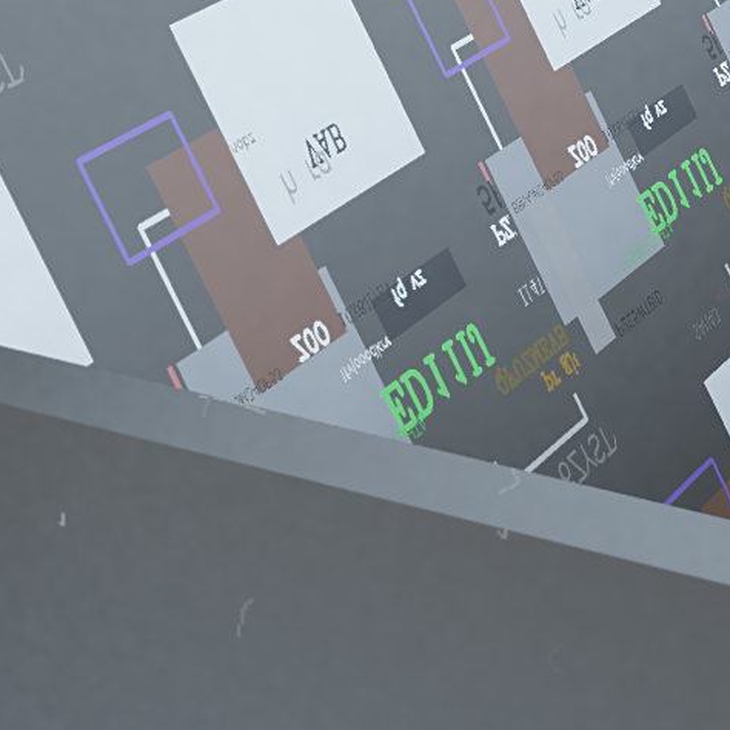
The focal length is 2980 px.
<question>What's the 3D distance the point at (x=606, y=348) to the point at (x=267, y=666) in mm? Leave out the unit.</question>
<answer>138</answer>
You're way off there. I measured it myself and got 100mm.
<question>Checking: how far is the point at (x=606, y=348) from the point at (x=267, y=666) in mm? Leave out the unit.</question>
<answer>100</answer>
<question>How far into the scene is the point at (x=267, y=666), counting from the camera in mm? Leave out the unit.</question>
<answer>144</answer>
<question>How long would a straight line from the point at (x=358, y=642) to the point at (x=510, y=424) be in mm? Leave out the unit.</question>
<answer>86</answer>
